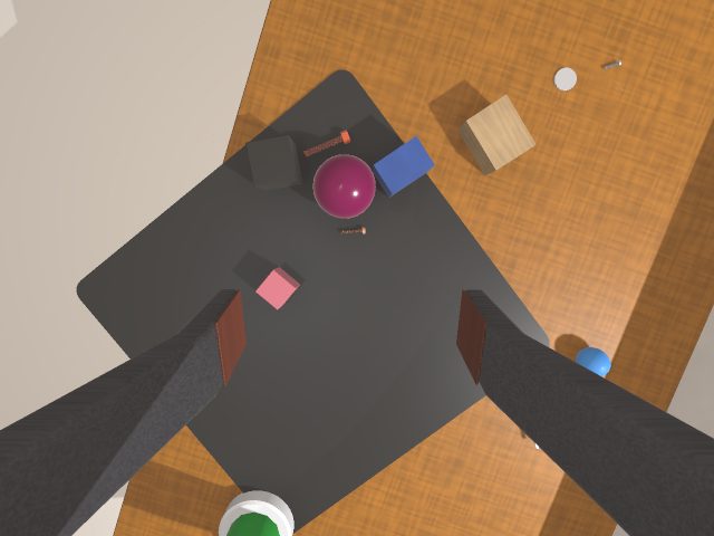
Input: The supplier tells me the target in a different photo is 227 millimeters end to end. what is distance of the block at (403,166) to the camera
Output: about 383 millimeters
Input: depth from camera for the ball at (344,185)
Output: about 365 millimeters
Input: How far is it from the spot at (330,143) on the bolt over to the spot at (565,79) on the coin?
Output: about 271 millimeters
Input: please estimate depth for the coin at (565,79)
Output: about 416 millimeters
